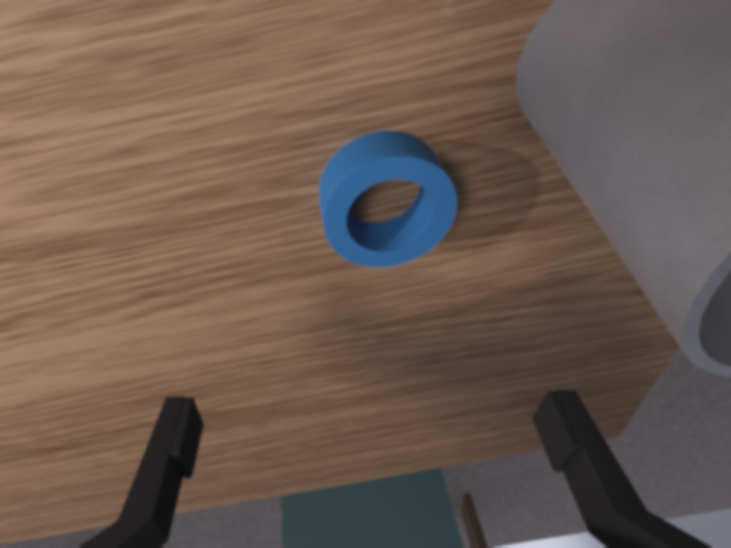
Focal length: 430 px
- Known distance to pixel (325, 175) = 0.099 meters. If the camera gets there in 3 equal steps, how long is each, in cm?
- That would be 3.3cm.
